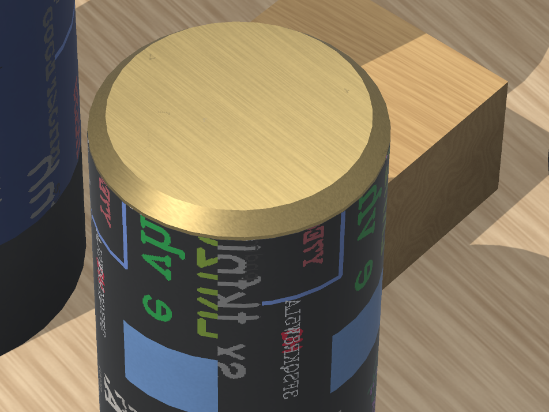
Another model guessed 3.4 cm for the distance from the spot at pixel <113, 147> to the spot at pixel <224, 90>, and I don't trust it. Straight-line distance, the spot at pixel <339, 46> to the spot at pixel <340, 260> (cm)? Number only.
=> 14.6
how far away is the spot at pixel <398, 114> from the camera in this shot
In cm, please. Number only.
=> 77.6
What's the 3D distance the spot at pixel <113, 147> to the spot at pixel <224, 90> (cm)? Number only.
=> 2.9
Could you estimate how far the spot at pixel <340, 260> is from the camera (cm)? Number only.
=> 65.7
